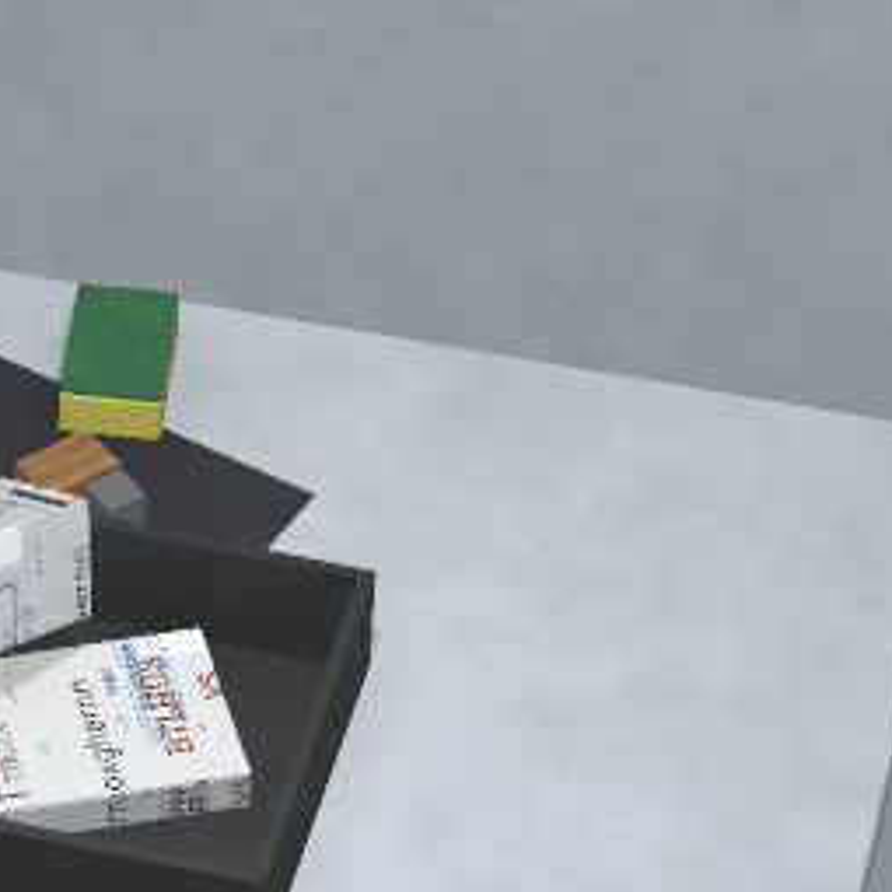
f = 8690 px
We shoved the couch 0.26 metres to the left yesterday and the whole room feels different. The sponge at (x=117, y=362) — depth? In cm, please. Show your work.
Real span ≈ 6.2 cm
Edge pixels: (66, 356), (171, 366)
Apparent span = √((171 - 66)² + (366 - 356)²) = 105 px
Distance = focal length × real span / apparent span = 8690 × 6.2 / 105 = 513.1 cm
